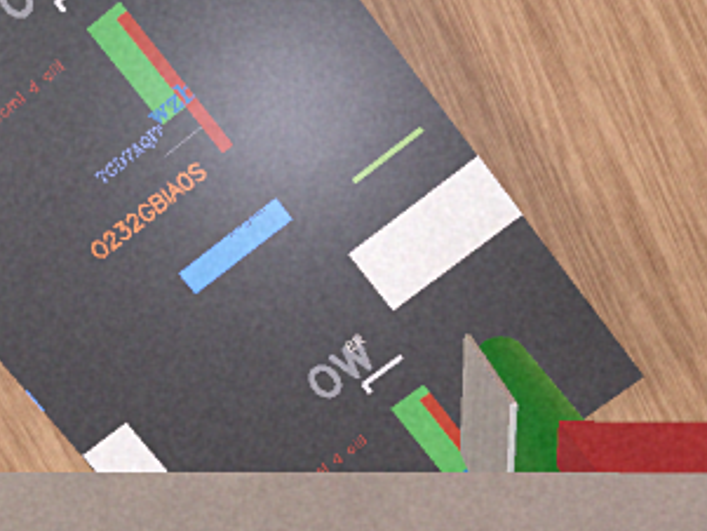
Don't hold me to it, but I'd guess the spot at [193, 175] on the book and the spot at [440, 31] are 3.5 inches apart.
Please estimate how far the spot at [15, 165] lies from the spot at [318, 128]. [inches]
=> 3.7
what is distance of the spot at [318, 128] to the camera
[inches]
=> 10.7
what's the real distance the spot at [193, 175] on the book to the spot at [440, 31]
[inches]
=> 3.8
